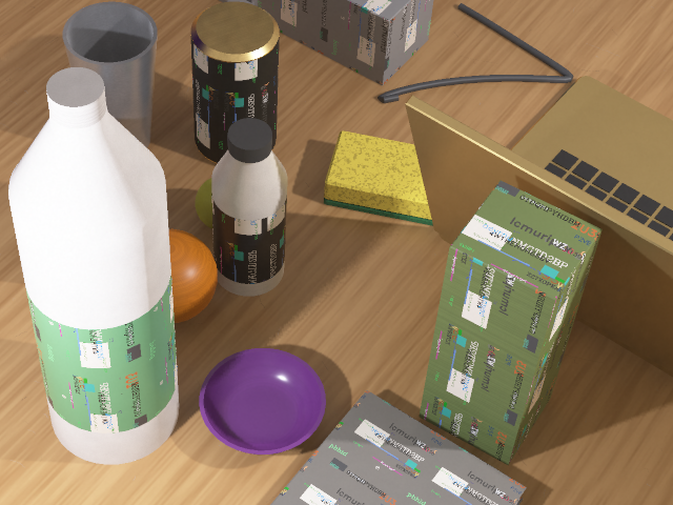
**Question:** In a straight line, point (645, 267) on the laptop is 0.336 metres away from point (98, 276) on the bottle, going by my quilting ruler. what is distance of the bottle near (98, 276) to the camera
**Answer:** 0.798 metres

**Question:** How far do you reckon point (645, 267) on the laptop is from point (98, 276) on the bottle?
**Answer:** 0.336 metres

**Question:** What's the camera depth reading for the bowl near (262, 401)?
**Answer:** 0.988 metres

